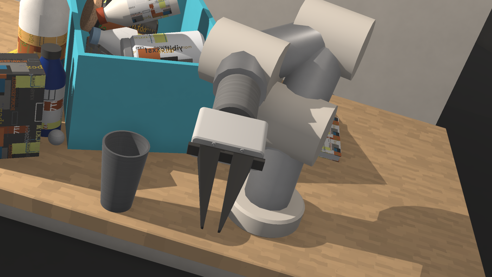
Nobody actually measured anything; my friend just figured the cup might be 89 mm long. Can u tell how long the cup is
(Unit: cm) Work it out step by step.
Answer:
Depth ≈ 88.4 cm
Endpoints: (123, 211), (126, 130)
Span in pixels = sqrt((126 - 123)^2 + (211 - 130)^2) = 81 px
Focal length ≈ 610 px
Physical span = depth * span in pixels / focal length = 88.4 * 81 / 610 = 11.7 cm
